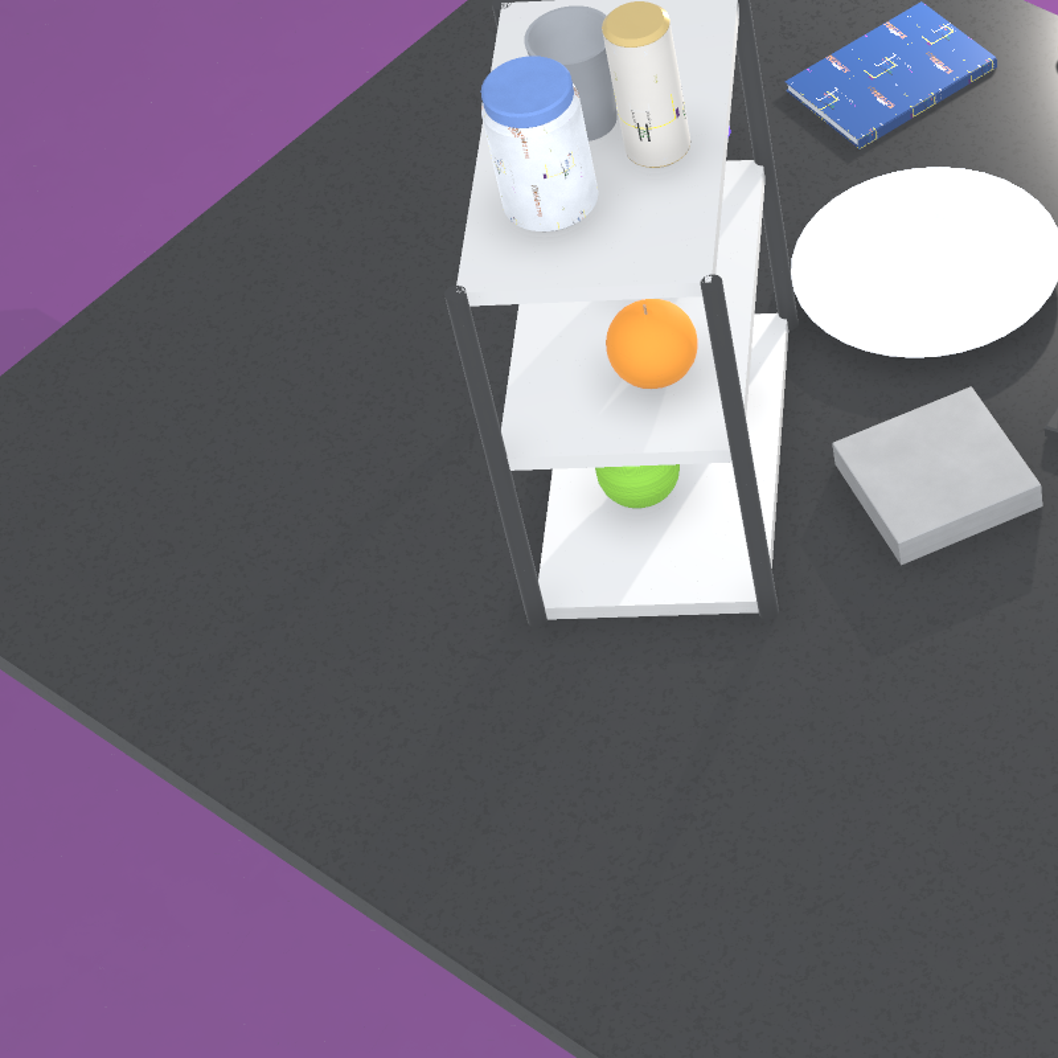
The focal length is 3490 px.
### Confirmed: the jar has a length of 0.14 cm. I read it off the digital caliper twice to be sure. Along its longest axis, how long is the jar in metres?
About 0.14 m, going by the photo. Is 0.14 cm a typo?

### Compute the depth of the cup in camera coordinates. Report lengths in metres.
Roughly 2.82 m.

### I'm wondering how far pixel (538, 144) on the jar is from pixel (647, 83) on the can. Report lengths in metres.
Roughly 0.1 m.

